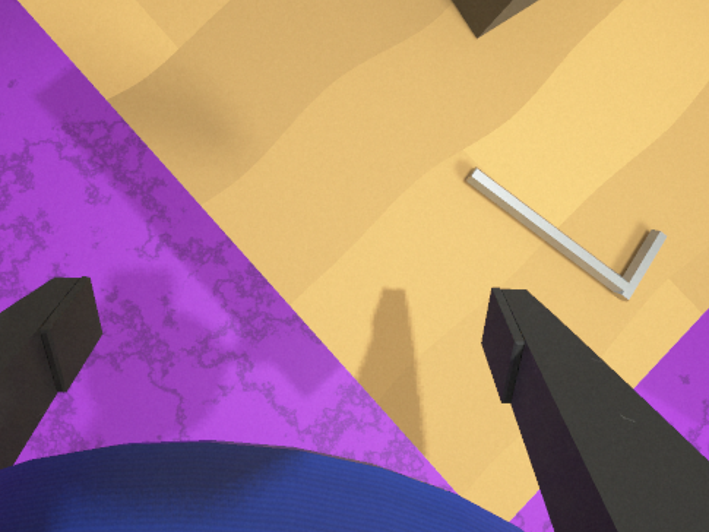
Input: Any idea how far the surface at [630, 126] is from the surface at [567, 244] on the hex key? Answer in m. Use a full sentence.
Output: The Euclidean distance from the surface at [567, 244] on the hex key to the surface at [630, 126] measures 0.059 m.
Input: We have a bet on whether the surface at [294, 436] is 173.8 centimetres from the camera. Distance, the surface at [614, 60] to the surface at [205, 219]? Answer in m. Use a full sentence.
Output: A string stretched from the surface at [614, 60] to the surface at [205, 219] would measure 0.641 m.
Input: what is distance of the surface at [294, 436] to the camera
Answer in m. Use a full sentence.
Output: The camera is separated from the surface at [294, 436] by 0.795 m.
